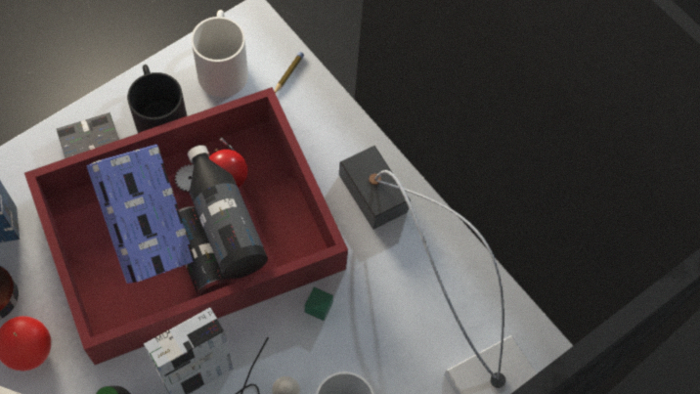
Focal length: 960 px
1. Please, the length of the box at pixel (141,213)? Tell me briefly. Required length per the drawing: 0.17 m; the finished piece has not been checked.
0.18 m, roughly.
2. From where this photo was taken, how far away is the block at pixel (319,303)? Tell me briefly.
Looks like 1.41 m.
